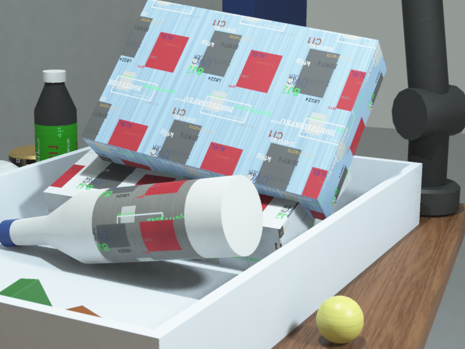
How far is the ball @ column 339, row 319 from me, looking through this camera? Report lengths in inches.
31.4 inches
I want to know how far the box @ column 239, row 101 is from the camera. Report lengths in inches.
40.6 inches
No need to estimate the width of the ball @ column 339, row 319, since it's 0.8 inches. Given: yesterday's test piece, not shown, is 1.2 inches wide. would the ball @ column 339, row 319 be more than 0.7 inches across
Yes
